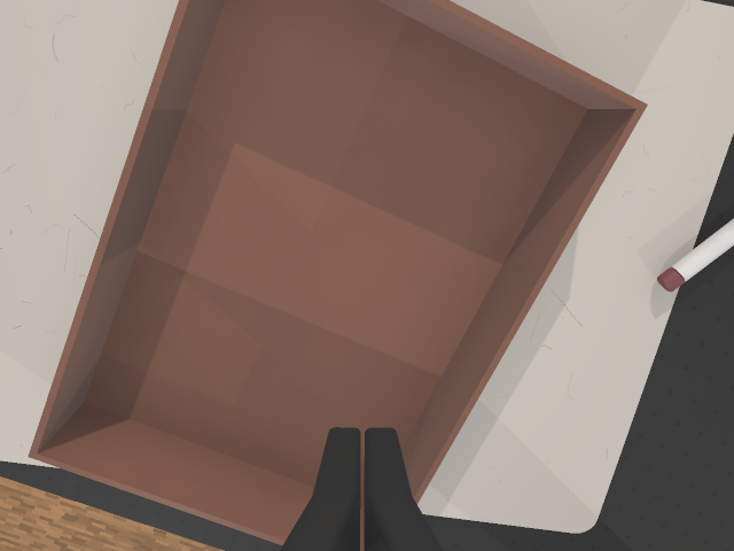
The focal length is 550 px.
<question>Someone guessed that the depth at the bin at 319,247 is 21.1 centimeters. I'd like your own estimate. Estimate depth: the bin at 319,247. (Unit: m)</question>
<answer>Around 0.291 metres.</answer>
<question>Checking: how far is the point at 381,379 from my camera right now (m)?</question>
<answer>It's 0.314 metres away.</answer>
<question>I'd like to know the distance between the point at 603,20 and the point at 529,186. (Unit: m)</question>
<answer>They're about 0.085 metres apart.</answer>
